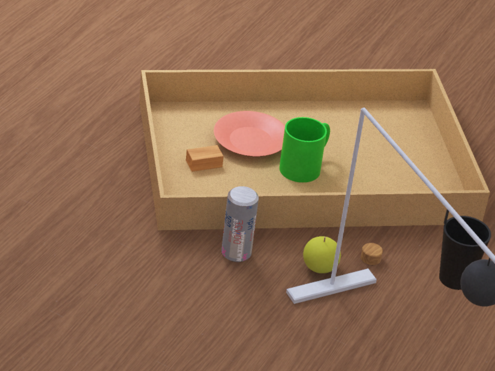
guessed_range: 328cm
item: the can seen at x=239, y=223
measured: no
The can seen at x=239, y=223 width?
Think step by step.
Depth ≈ 242.2 cm
Edge pixels: (224, 222), (254, 225)
Size in the image = sqrt((254 - 224)^2 + (225 - 222)^2) = 30 px
Focal length ≈ 1410 px
Actual size = depth * size in the image / focal length = 242.2 * 30 / 1410 = 5.2 cm
